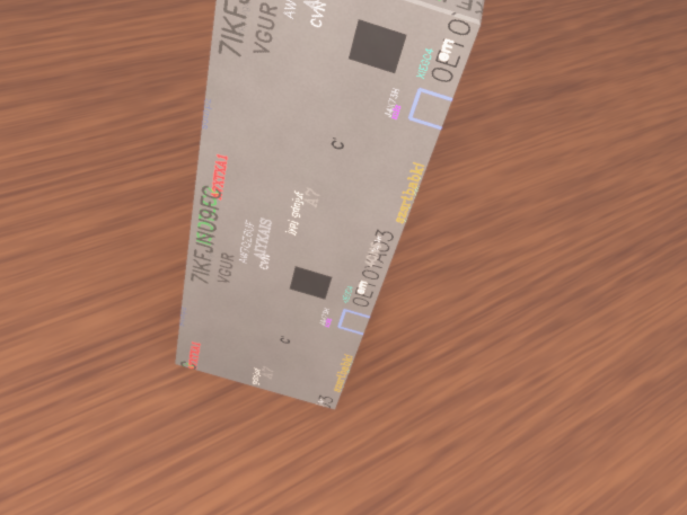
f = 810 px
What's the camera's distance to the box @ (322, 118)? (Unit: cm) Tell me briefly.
Depth: 24.2 cm.
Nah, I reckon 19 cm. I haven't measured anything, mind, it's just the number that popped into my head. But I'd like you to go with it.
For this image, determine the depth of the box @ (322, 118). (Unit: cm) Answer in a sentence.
The box @ (322, 118) sits about 24.2 cm away.
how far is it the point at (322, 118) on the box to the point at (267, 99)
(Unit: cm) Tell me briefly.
Approximately 1.7 cm.
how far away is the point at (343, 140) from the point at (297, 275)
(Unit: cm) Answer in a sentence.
I'd say 6.5 cm.
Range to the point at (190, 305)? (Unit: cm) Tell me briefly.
31.7 cm or so.
